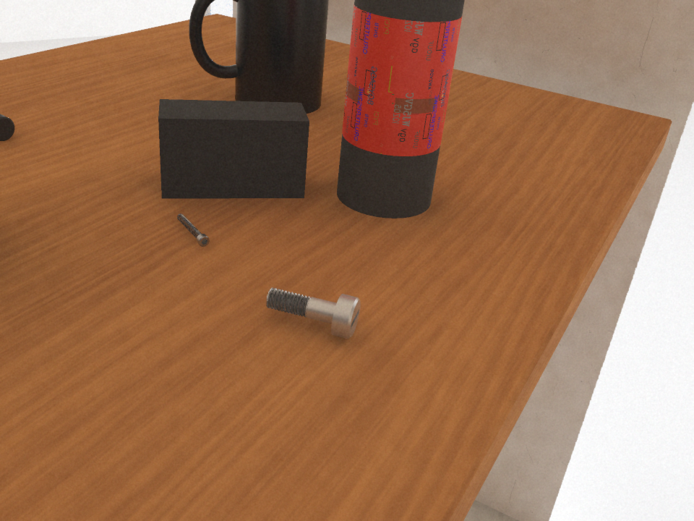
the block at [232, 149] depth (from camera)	41.9 cm
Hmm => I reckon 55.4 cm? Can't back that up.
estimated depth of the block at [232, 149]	41.9 cm
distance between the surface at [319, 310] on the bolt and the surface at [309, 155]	20.9 cm
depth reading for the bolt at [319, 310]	31.9 cm
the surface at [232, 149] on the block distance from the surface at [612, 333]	56.7 cm
